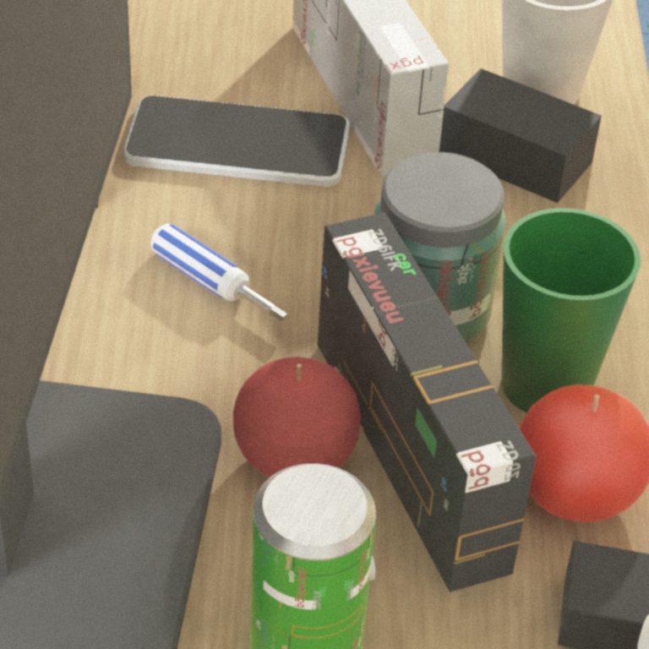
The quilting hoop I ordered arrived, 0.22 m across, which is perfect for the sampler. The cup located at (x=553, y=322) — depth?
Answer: 0.905 m
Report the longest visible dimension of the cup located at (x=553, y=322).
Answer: 0.095 m
